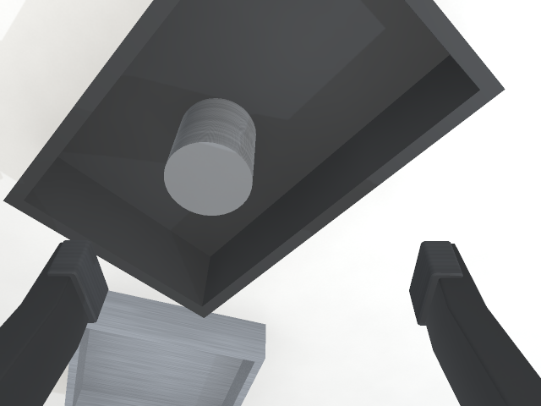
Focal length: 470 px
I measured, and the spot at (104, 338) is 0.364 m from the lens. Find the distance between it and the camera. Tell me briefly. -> It's 0.364 m.
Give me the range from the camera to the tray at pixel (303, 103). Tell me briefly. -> The camera is 0.246 m from the tray at pixel (303, 103).
